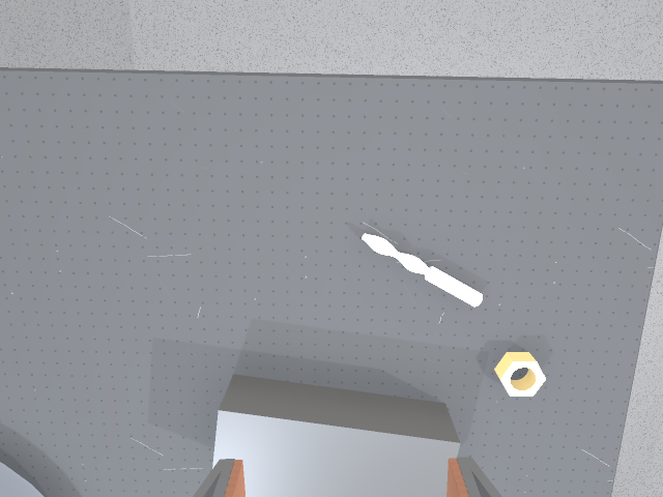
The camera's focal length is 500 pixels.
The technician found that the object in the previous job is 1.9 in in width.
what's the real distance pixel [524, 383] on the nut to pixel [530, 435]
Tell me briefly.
About 1.8 in, straight-line.
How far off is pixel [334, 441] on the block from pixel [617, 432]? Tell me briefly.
About 8 in.
